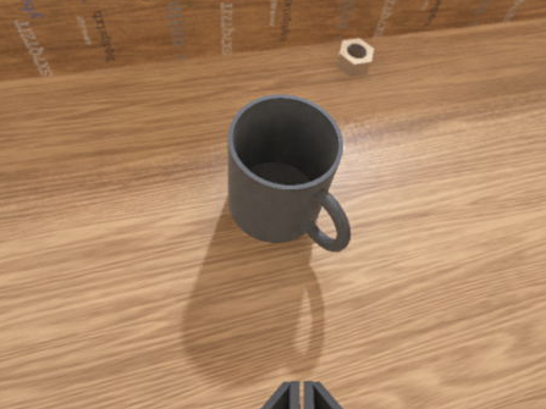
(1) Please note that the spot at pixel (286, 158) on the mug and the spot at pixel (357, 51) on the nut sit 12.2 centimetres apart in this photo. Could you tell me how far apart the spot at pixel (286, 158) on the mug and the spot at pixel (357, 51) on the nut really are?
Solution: 12.2 centimetres.
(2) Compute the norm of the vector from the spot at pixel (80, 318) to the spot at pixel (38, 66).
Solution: About 49 centimetres.
